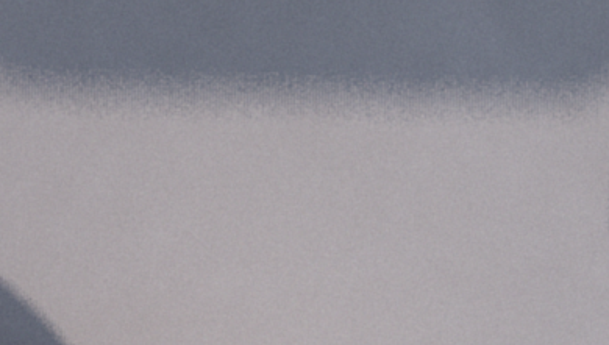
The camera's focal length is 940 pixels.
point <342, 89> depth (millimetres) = 155
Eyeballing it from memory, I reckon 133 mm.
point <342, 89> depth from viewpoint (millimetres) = 155
